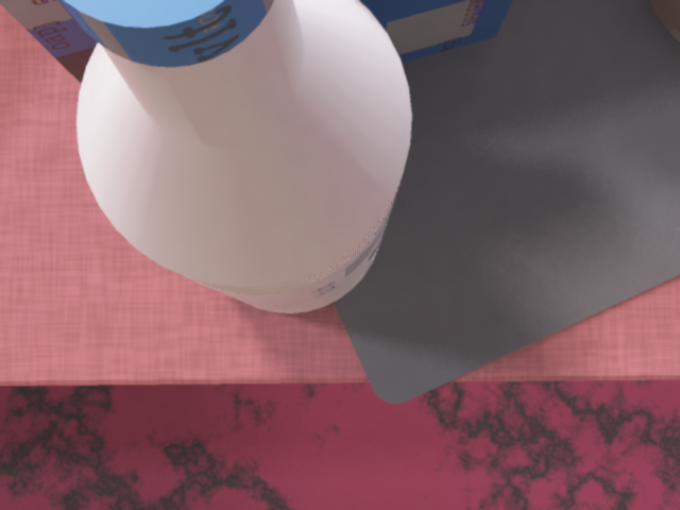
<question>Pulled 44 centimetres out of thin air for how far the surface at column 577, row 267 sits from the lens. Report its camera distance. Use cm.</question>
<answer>41.7</answer>
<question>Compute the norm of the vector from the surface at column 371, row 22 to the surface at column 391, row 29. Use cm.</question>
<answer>14.7</answer>
